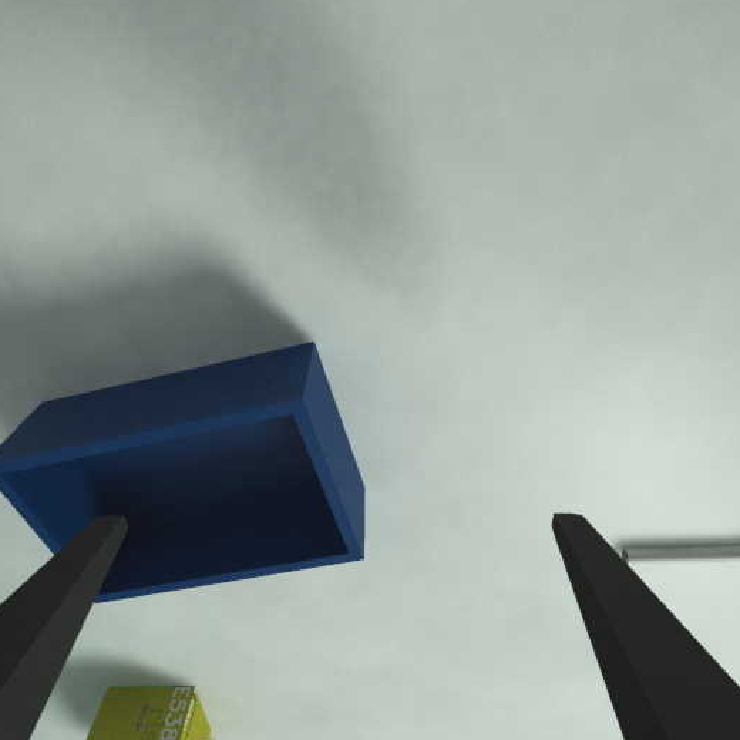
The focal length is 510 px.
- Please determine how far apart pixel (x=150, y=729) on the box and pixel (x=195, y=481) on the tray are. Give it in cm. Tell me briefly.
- Around 14.5 centimetres.
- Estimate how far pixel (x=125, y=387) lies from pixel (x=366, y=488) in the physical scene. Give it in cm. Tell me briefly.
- Roughly 8.7 centimetres.
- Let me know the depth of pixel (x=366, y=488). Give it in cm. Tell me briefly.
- Maybe 18.4 centimetres.
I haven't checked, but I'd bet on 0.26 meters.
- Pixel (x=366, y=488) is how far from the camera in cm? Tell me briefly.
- Approximately 18.4 centimetres.
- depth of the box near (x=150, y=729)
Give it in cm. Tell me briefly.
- About 23.6 centimetres.
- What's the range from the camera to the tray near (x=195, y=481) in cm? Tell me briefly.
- Roughly 17.8 centimetres.
